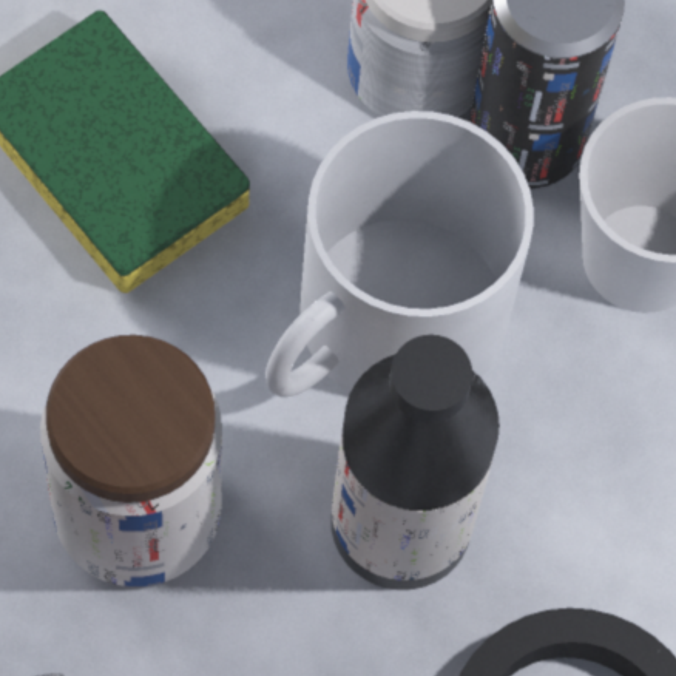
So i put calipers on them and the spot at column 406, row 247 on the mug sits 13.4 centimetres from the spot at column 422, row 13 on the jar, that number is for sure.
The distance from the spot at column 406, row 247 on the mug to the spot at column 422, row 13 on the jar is 13.4 centimetres.
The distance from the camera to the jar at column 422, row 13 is 140.7 centimetres.
